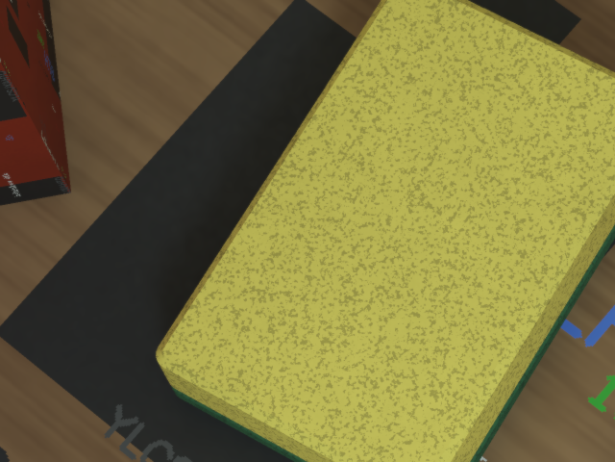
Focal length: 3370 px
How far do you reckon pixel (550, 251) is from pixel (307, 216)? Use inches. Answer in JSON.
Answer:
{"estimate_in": 2.2}
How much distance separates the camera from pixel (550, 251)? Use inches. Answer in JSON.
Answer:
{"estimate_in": 29.8}
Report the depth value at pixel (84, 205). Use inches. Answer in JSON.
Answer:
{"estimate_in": 31.7}
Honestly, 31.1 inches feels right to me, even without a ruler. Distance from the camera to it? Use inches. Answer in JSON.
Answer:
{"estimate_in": 31.7}
